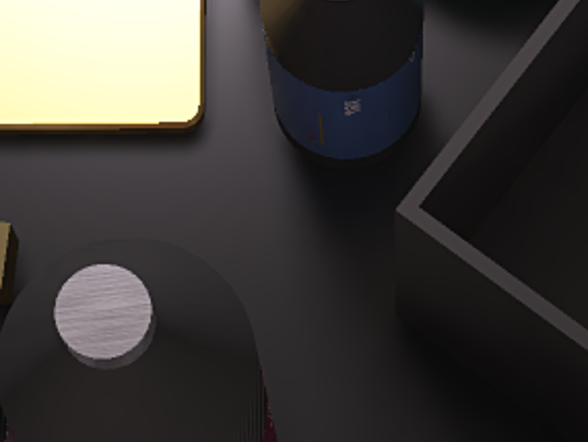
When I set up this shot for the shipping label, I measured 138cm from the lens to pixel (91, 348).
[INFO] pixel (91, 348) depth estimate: 138cm
